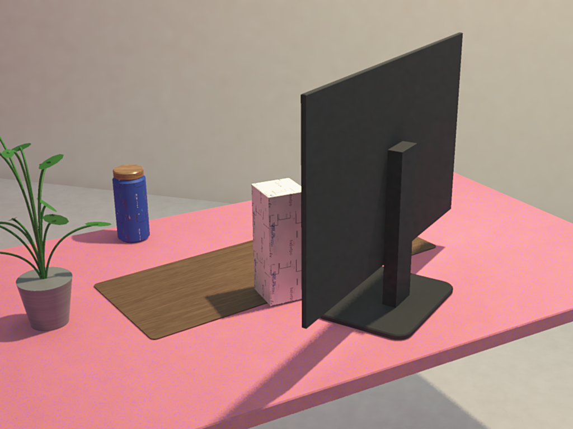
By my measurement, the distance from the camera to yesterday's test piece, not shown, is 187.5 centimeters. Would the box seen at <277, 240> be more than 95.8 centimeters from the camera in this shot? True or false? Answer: True.
